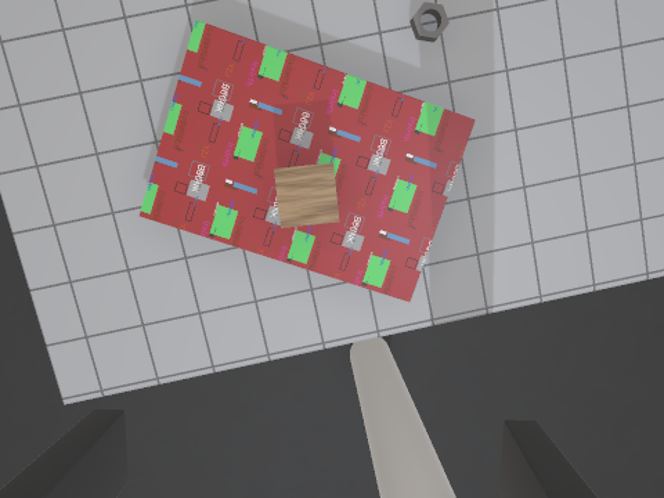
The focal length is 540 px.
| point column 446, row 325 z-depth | 1203 millimeters |
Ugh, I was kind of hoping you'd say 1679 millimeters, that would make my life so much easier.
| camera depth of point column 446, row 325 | 1203 millimeters |
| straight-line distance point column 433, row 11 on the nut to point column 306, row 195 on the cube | 186 millimeters |
